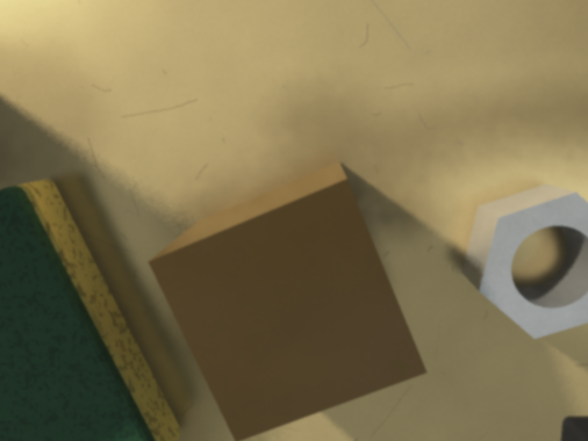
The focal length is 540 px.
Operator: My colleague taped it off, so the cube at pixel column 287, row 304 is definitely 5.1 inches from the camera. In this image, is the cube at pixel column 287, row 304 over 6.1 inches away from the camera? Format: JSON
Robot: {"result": false}
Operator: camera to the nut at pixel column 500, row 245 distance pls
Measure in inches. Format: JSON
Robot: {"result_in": 6.1}
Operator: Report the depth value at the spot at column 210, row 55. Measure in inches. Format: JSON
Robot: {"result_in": 6.7}
